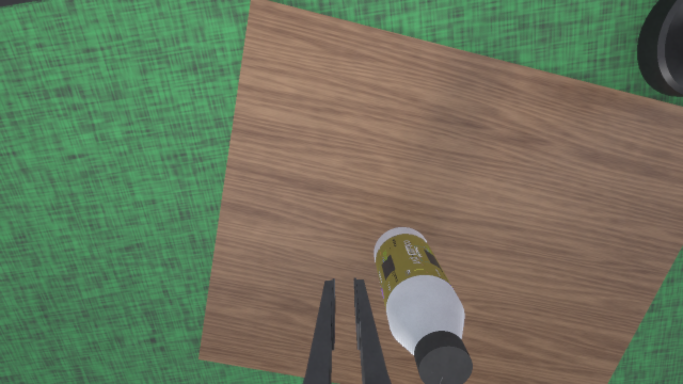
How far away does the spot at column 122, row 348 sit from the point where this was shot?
371 mm.
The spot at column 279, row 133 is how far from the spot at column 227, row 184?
63 mm.
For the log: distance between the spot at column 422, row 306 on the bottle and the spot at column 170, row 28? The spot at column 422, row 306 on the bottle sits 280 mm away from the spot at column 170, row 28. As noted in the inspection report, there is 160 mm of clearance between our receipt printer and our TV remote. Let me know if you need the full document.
280 mm.
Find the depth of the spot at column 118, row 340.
376 mm.
